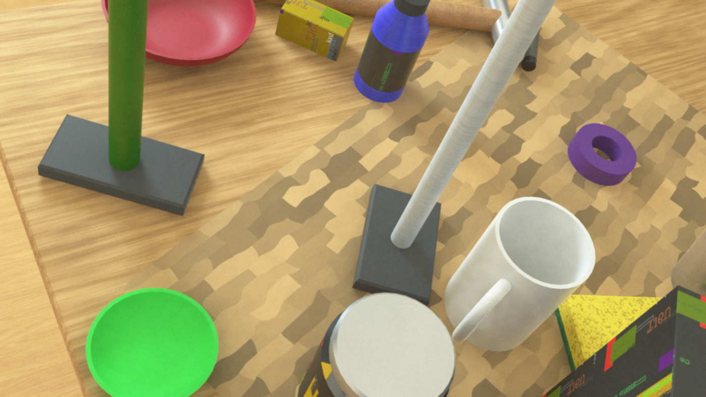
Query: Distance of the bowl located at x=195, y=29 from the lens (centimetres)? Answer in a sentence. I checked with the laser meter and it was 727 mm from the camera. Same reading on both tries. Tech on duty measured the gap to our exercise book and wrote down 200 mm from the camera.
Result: The answer is 72.7 centimeters.
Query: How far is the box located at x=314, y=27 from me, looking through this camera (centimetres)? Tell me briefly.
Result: 73.2 centimeters.
